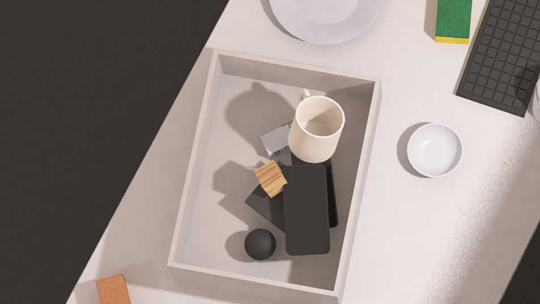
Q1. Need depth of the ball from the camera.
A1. about 4.01 metres

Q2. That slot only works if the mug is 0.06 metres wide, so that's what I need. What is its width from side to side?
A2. about 0.09 metres

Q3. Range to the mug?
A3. about 4.06 metres

